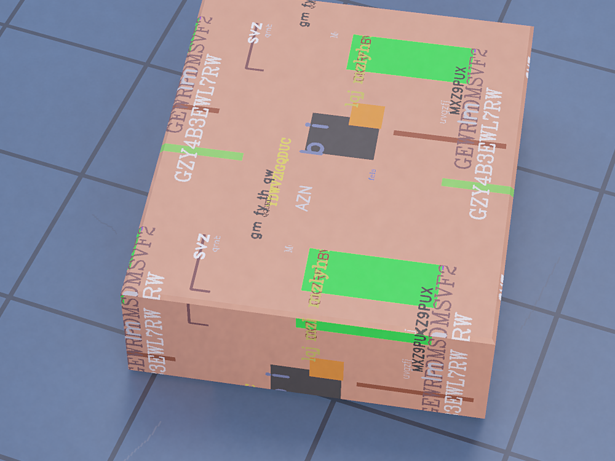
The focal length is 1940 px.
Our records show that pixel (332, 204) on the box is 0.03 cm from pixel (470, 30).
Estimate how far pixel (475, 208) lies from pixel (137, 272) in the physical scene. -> ~7 cm.
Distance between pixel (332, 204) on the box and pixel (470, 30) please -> About 5.9 cm, going by the photo. Is 0.03 cm a typo?
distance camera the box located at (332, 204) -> ~39.3 cm.
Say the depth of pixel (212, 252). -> ~38.5 cm.
